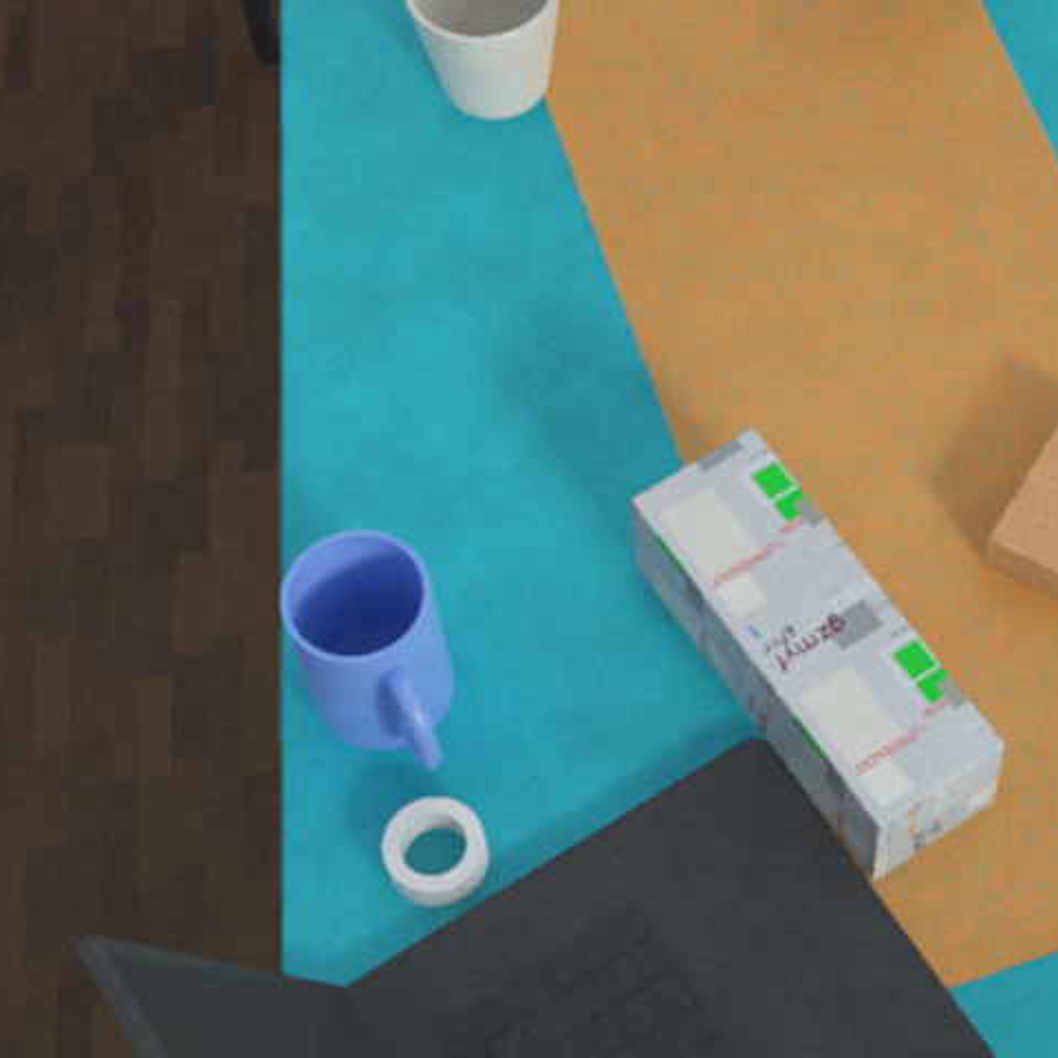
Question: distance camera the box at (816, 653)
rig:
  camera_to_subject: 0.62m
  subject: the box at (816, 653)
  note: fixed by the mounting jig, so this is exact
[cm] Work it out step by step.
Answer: Depth = 62.0 cm, as given
So the depth is 62.0 cm.
